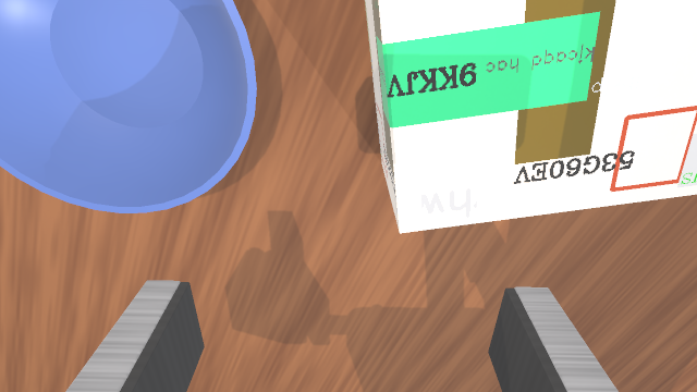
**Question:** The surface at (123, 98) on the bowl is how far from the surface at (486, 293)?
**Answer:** I get 21 centimeters.

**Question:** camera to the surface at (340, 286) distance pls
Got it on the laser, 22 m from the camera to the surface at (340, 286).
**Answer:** 22 m can't be right. It looks like about 22 centimeters.

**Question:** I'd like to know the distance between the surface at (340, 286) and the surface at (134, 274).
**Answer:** It comes to 11 centimeters.

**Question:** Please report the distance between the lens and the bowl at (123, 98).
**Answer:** Somewhere near 17 centimeters.

